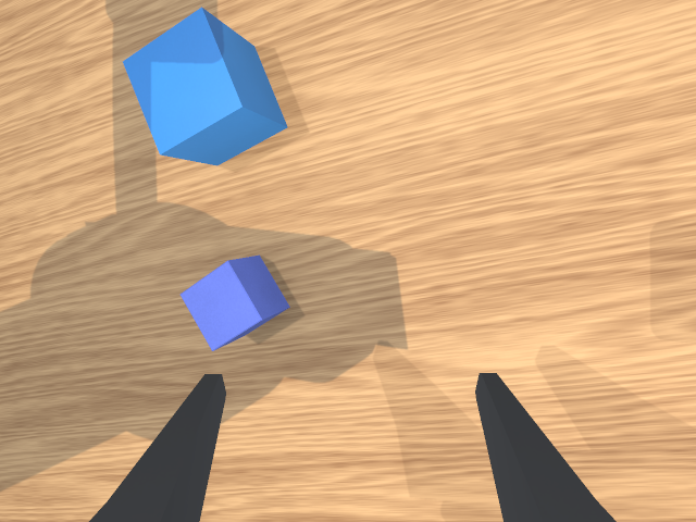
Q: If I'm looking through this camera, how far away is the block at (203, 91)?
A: 0.161 metres or so.
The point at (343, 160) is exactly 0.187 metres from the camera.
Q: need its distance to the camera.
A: 0.187 metres.
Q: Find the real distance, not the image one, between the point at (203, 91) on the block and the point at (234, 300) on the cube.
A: Straight line: 0.077 metres.
